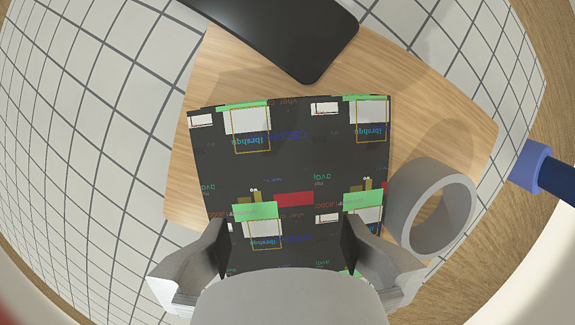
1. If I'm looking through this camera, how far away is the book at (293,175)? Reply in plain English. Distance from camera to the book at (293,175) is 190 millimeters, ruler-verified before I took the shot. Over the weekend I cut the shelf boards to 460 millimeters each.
The camera sees the book at (293,175) at a depth of 190 millimeters.
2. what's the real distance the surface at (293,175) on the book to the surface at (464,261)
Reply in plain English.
The Euclidean distance from the surface at (293,175) on the book to the surface at (464,261) measures 3091 millimeters.
